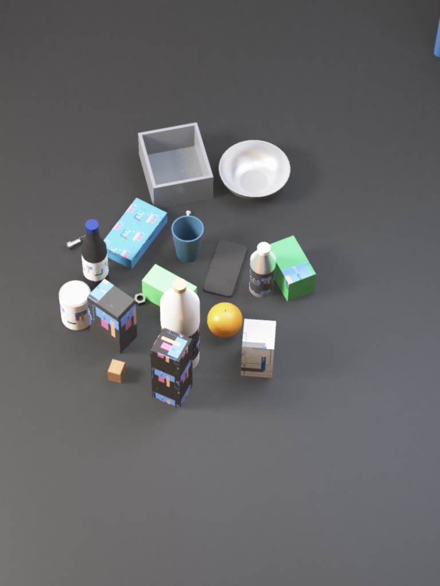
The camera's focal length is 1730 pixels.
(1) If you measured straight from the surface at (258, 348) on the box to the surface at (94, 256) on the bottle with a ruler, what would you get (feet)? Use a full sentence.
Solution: From the surface at (258, 348) on the box to the surface at (94, 256) on the bottle it is 1.5 ft.
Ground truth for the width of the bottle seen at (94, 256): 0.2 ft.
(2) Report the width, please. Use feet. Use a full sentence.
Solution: The width across the bottle seen at (94, 256) works out to 0.2 ft.
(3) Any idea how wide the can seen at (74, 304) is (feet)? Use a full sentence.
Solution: For the can seen at (74, 304), the width is 0.2 ft.
